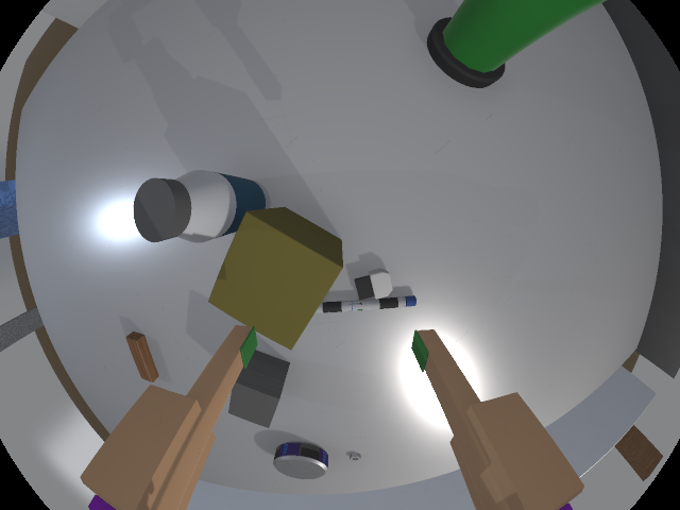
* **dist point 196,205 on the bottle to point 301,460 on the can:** 35.1 centimeters
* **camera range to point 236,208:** 13.8 centimeters
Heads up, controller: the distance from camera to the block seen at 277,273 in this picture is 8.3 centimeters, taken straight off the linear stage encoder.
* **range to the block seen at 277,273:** 8.3 centimeters
